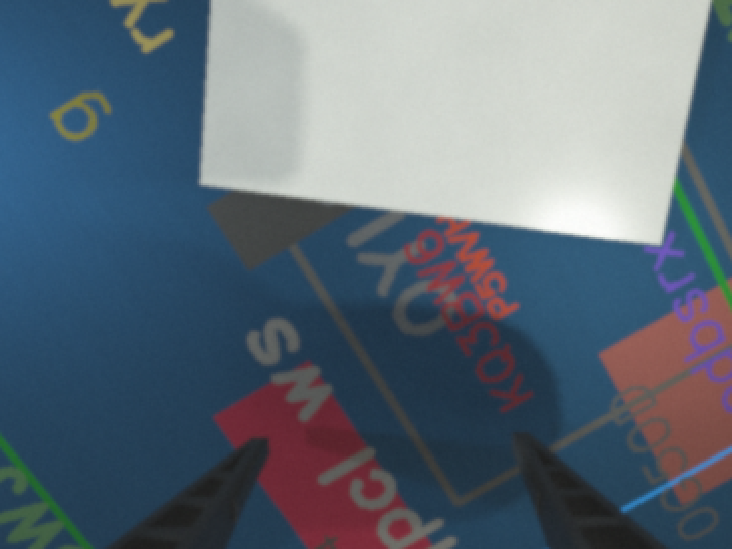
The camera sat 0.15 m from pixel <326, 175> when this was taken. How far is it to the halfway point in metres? 0.075 m
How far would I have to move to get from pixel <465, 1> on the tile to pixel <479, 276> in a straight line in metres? 0.078 m
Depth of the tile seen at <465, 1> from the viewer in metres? 0.139 m
